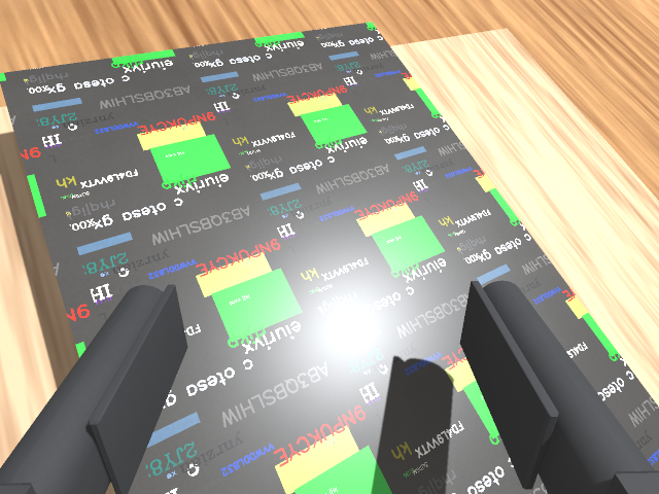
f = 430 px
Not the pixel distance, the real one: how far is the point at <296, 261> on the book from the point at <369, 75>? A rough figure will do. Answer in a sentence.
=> Measured in 3D, the distance from the point at <296, 261> on the book to the point at <369, 75> is 10 centimeters.
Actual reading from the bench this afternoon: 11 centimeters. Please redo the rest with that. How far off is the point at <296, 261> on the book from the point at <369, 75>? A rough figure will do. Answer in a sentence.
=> From the point at <296, 261> on the book to the point at <369, 75> it is 11 centimeters.
